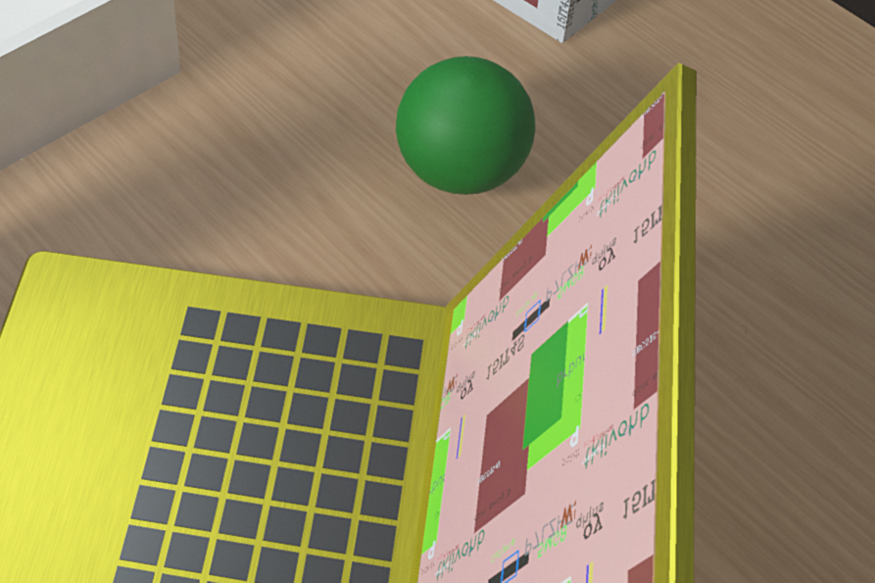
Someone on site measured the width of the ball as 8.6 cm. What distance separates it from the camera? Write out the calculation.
True size = 8.6 cm (from the question)
Edges: (416, 174), (515, 76)
Size in the image = √((515 − 416)² + (174 − 76)²) = 139 px
Focal length ≈ 1510 px
Distance = focal length × true size / size in the image = 1510 × 8.6 / 139 = 93.4 cm
